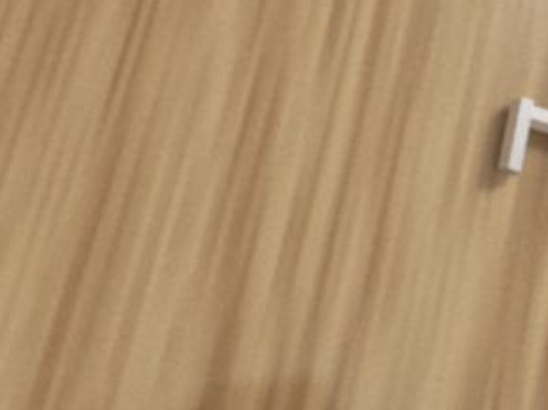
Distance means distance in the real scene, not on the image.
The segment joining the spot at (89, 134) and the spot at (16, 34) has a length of 0.9 inches.
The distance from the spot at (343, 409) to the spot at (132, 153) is 2.2 inches.
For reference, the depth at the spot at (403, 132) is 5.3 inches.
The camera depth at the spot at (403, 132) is 5.3 inches.
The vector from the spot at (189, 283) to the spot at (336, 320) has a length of 1 inch.
